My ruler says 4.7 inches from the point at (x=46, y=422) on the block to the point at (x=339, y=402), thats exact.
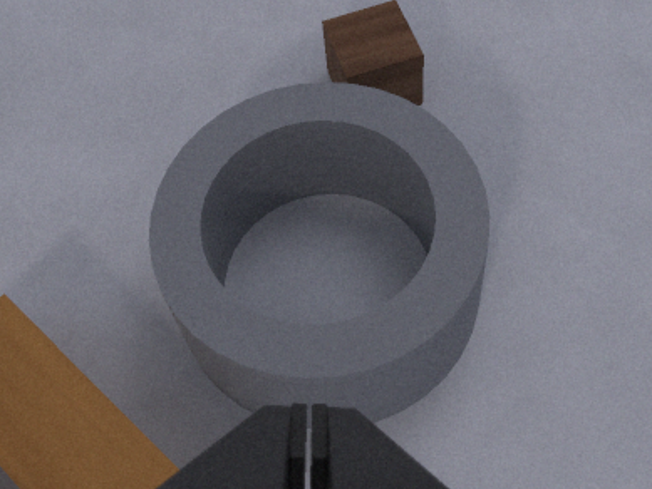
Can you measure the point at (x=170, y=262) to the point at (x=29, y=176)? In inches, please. 5.7
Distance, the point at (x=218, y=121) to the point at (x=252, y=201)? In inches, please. 1.9
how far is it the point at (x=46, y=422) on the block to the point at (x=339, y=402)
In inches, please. 4.7
